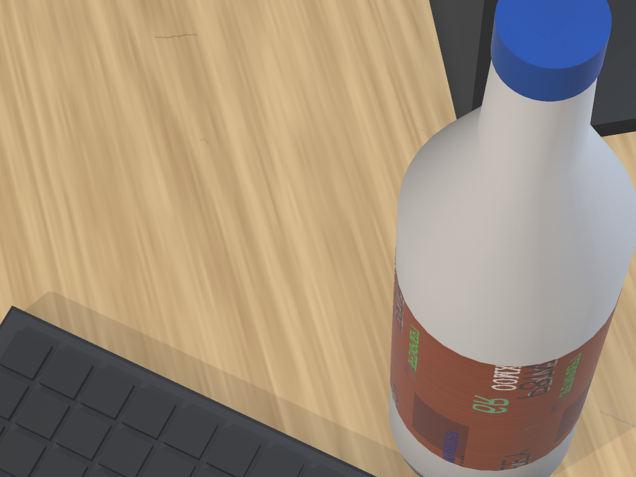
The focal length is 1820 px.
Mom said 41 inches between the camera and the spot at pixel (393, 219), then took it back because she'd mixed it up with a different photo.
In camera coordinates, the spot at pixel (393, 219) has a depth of 30.7 inches.
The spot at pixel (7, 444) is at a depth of 28.4 inches.
